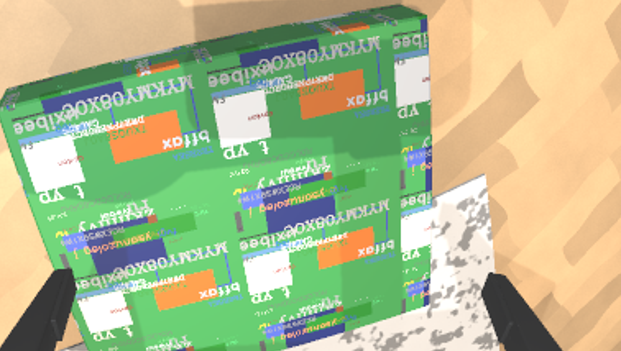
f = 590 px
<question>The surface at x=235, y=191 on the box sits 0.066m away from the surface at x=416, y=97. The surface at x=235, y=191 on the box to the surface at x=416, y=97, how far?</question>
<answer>0.066m</answer>
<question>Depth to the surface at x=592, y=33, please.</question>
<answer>~0.232m</answer>
